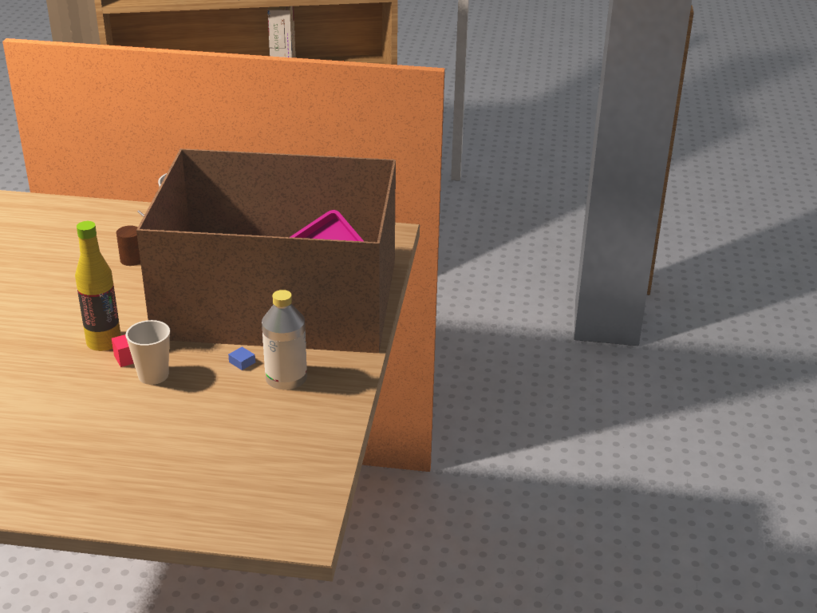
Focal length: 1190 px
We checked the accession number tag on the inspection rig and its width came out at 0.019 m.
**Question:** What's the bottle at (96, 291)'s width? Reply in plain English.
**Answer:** Just about 0.06 m.

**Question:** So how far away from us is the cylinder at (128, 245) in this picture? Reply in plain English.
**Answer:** 2.24 m.

